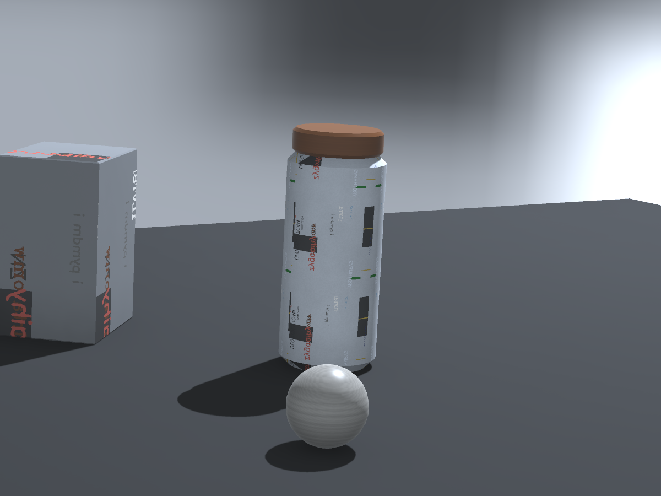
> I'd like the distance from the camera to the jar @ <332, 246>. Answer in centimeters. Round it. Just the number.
91
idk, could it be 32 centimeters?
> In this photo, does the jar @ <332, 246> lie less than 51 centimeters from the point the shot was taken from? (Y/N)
N
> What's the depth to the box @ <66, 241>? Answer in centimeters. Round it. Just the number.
96
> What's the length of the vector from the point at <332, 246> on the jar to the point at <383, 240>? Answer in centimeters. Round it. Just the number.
48
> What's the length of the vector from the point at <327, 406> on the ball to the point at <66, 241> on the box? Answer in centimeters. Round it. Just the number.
27
